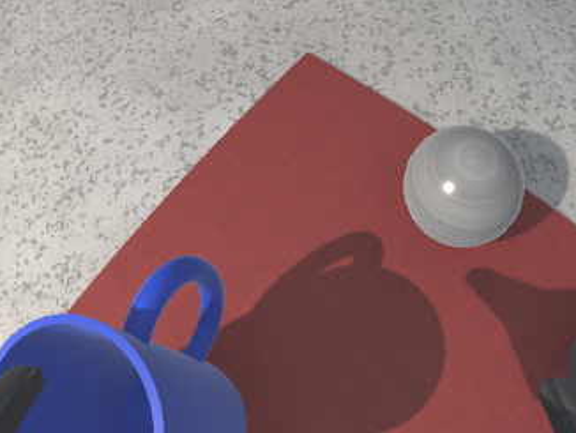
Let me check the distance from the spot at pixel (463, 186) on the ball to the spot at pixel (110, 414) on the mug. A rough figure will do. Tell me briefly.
About 7 inches, straight-line.
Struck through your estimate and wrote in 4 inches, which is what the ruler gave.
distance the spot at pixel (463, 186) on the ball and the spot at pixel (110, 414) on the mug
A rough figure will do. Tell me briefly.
4 inches
